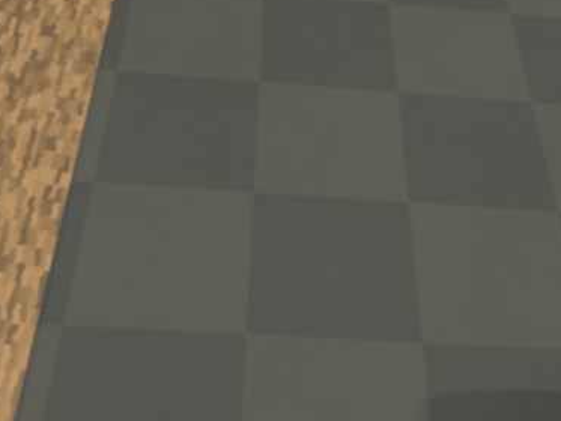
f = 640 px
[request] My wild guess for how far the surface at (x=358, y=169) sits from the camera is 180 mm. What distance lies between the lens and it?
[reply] 182 mm
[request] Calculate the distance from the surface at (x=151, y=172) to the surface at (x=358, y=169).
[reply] 57 mm
